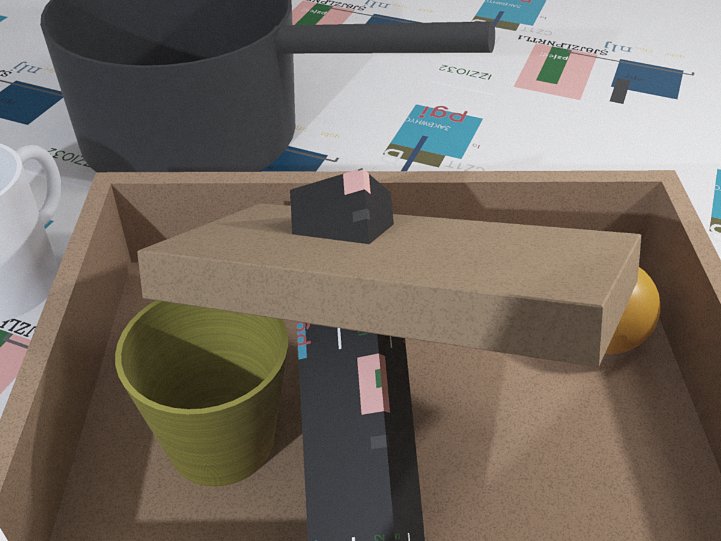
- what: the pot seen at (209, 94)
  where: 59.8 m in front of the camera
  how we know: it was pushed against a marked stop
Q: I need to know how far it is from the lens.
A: That 59.8 m doesn't fit this picture. I'd estimate 59.8 centimetres.
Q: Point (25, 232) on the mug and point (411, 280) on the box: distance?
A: 29.7 centimetres.
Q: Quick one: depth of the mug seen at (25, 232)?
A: 52.4 centimetres.
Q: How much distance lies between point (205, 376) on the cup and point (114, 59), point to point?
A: 39.5 centimetres.
